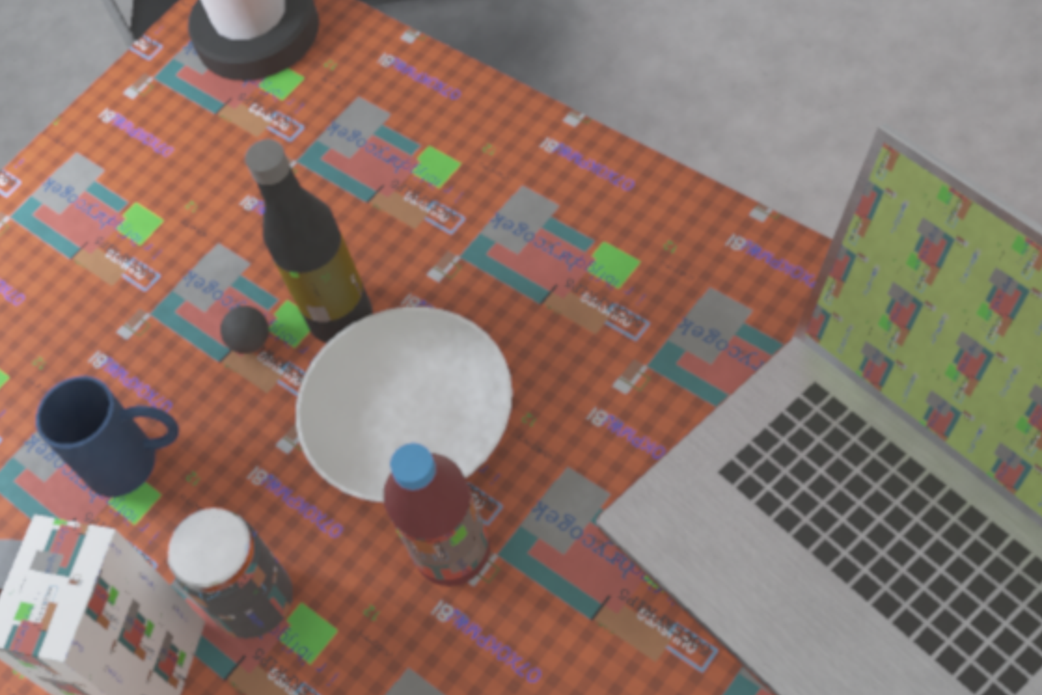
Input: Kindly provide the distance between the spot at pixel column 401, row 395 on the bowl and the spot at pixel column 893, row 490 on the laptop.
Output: approximately 40.4 cm
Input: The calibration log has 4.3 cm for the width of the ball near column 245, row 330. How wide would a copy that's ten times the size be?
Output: 43 cm
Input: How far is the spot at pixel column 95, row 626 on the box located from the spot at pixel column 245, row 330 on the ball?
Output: approximately 34.6 cm
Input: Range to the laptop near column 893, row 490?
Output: approximately 110.7 cm
